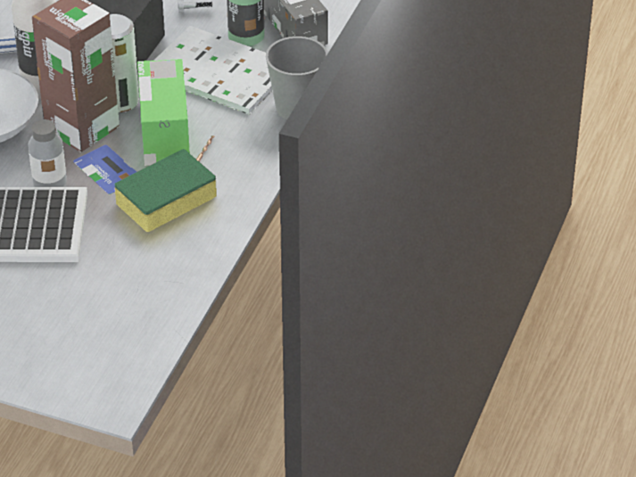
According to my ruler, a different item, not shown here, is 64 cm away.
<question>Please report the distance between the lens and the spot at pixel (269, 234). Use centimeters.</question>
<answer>358 cm</answer>
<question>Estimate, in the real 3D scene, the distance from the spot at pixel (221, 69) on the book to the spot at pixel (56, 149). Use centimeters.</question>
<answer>31 cm</answer>
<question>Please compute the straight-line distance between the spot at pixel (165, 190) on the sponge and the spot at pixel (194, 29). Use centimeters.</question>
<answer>37 cm</answer>
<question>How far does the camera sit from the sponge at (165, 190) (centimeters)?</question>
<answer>262 cm</answer>
